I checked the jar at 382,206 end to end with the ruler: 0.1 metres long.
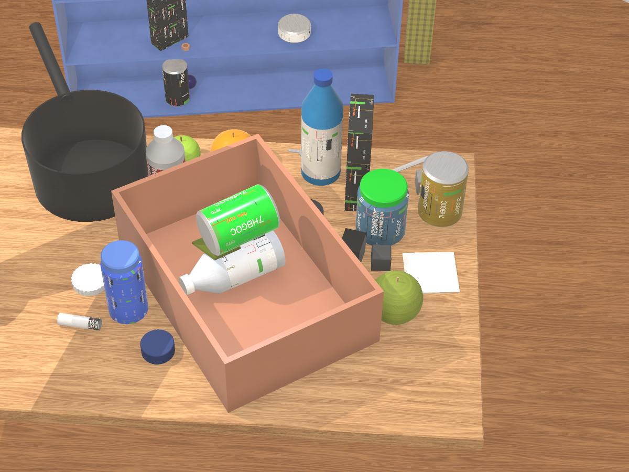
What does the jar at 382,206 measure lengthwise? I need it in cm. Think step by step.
Actual span = 10.0 cm (given)
No estimate is needed, so the answer is 10.0 cm.
